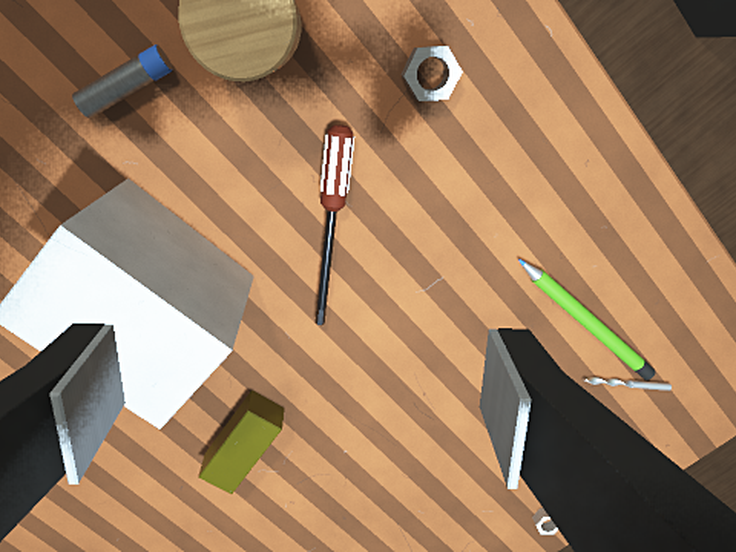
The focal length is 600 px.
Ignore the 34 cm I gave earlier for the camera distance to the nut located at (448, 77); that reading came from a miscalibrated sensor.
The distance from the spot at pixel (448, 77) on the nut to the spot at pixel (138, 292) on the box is 18.3 cm.
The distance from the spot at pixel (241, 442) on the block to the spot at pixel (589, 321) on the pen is 22.2 cm.
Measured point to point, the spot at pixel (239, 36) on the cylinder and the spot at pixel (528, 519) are 36.6 cm apart.
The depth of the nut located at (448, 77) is 30.7 cm.
